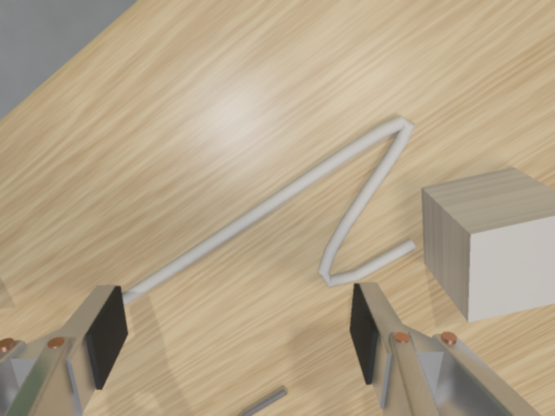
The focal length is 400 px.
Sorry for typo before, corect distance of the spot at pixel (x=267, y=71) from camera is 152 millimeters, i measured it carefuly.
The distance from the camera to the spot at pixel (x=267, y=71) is 152 millimeters.
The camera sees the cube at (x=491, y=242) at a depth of 145 millimeters.
